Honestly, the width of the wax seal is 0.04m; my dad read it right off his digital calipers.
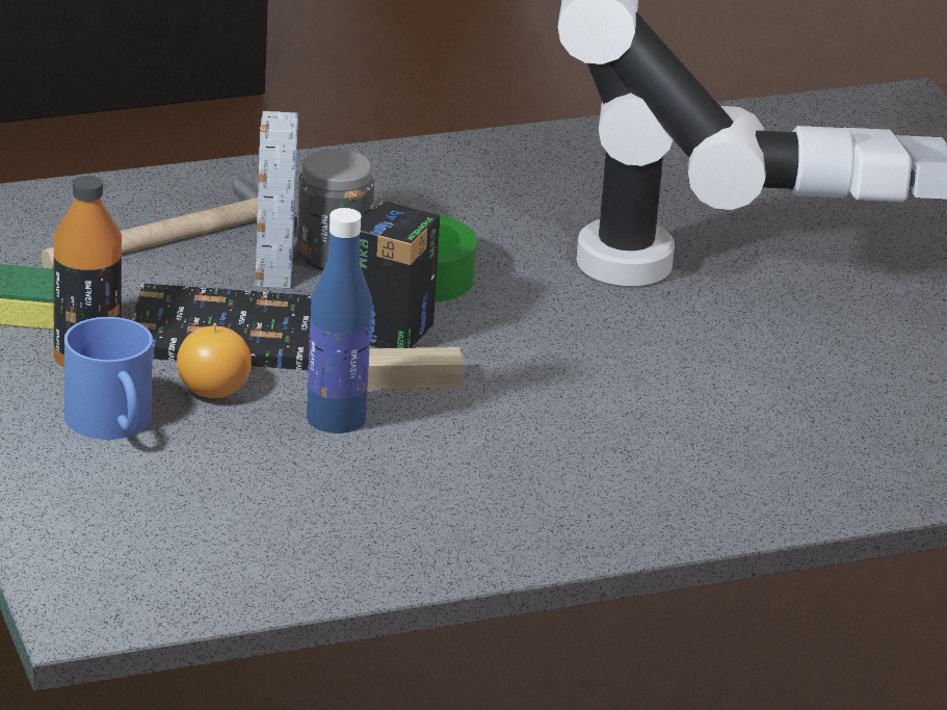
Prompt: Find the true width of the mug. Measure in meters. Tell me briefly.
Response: Close to 0.08m.

